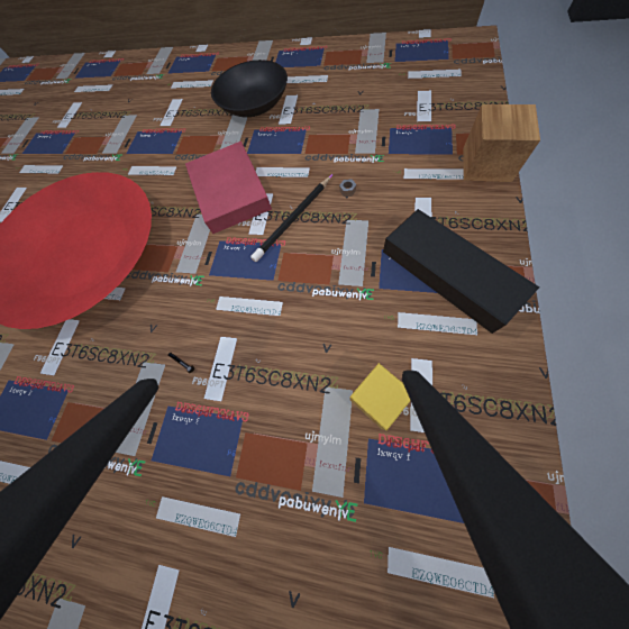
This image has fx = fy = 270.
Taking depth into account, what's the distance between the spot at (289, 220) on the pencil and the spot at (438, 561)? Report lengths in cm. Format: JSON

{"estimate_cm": 30.8}

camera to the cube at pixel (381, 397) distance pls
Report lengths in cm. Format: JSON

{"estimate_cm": 19.5}

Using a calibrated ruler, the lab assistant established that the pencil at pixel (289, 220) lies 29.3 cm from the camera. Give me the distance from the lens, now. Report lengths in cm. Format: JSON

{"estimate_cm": 29.3}

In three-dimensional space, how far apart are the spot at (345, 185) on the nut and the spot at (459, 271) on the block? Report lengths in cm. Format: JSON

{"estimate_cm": 15.8}

